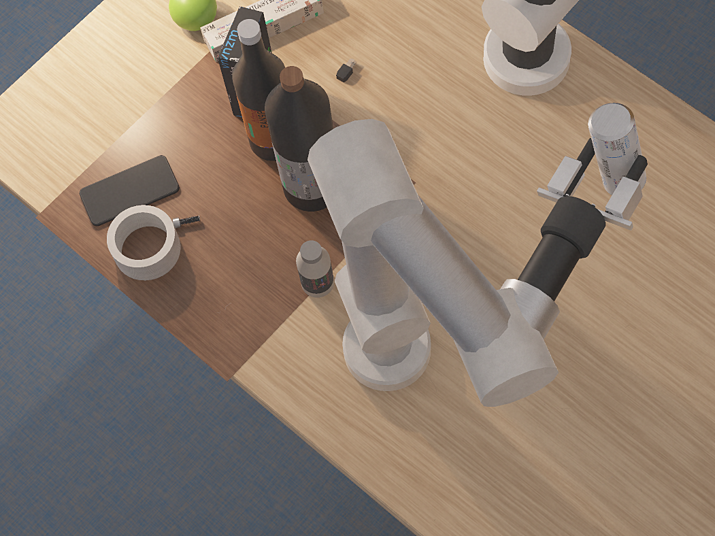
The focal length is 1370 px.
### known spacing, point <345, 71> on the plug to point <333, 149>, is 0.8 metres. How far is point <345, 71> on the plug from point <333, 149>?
0.8 metres, as you mentioned.

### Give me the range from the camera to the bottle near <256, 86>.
2.15 metres.

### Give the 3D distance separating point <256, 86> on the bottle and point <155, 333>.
I get 1.15 metres.

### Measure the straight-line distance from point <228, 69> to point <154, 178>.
I get 0.24 metres.

